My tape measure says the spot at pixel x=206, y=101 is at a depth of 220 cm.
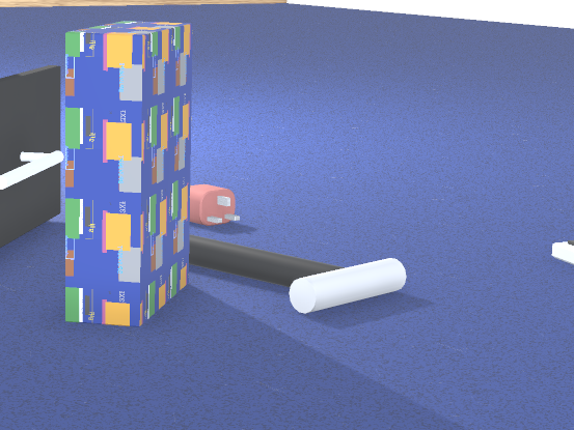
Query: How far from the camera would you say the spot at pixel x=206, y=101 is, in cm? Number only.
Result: 220
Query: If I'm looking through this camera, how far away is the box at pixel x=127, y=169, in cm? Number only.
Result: 95.4
